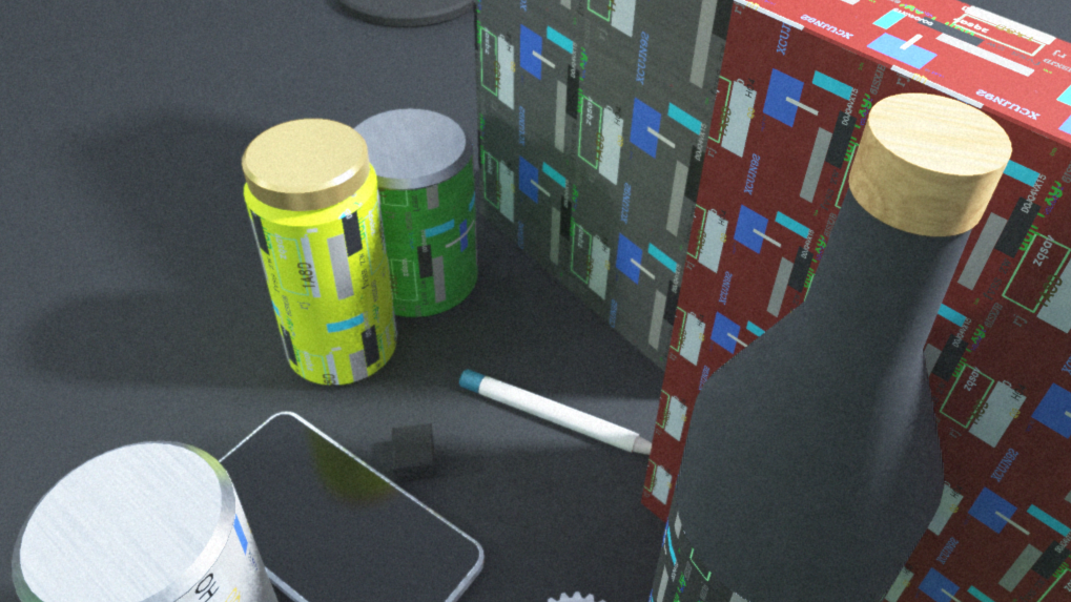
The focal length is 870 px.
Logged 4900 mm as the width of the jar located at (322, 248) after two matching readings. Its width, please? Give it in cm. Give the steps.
4900 mm can't be right, so I'll go by the picture.
Depth ~ 44.2 cm
Opposite edges: (263, 266), (382, 236)
Size in pixels = sqrt((382 - 263)**2 + (266 - 236)**2) = 123 px
Real size = depth * size in pixels / focal length = 44.2 * 123 / 870 = 6.2 cm
